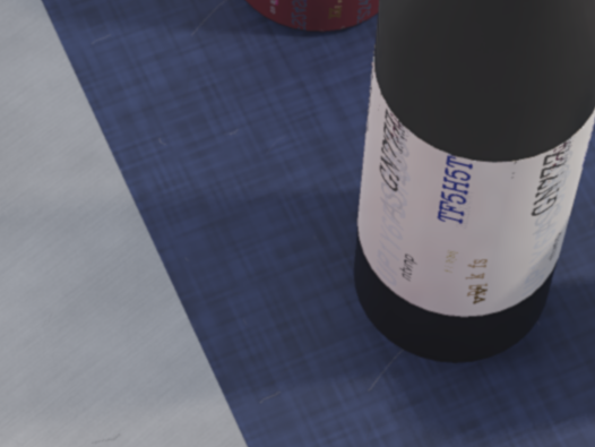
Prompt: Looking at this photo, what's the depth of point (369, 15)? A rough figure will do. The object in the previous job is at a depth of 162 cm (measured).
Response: 90 cm

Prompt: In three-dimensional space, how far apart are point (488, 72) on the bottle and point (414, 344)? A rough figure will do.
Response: 19 cm

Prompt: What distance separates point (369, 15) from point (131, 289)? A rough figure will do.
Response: 15 cm

